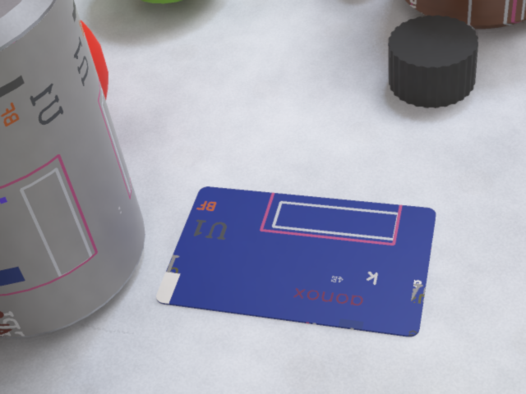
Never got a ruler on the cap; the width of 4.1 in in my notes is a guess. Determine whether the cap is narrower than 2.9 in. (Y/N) Y
